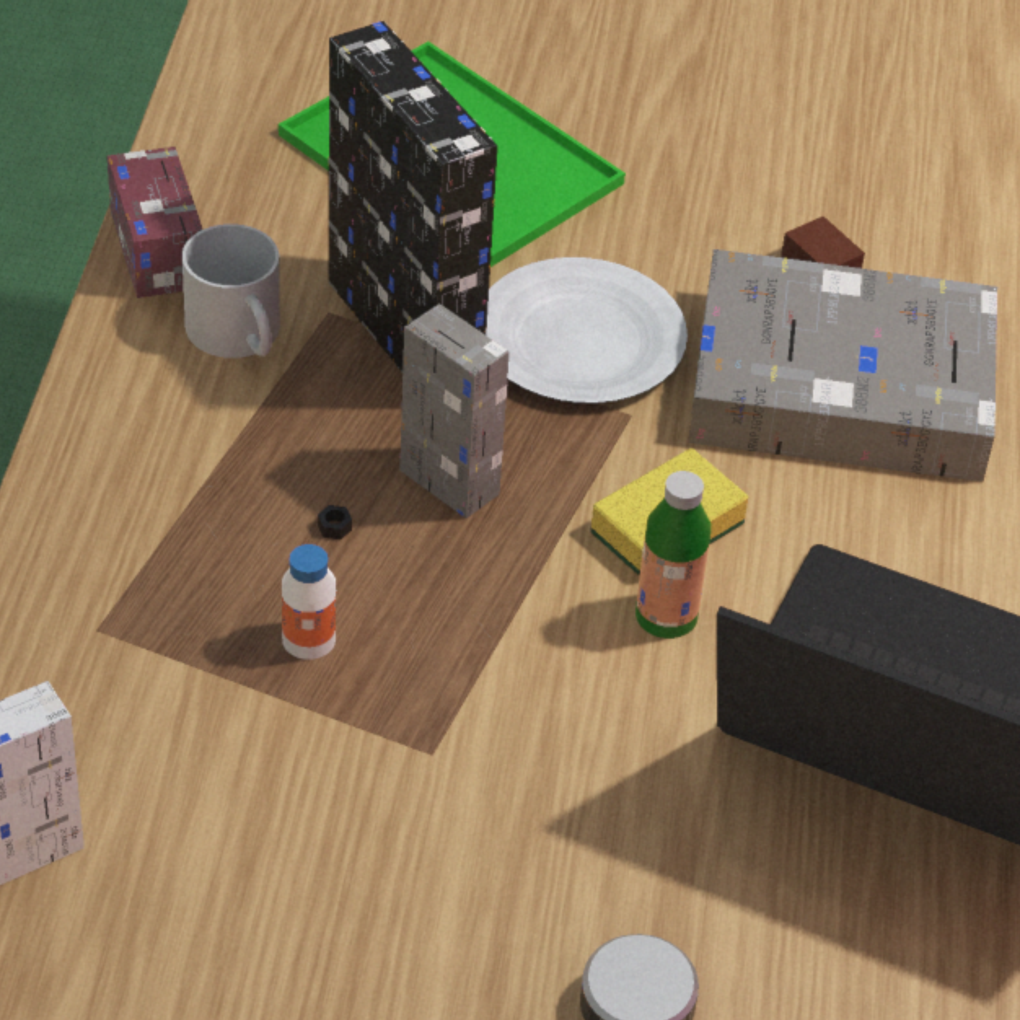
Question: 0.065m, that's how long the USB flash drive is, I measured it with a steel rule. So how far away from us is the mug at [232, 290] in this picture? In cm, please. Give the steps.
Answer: True span ≈ 12.0 cm
Opposite edges: (231, 224), (231, 357)
Span in pixels = 357 - 224 = 133 px
Focal length ≈ 2790 px
Distance from the camera = focal length × true span / span in pixels = 2790 × 12.0 / 133 = 251.7 cm
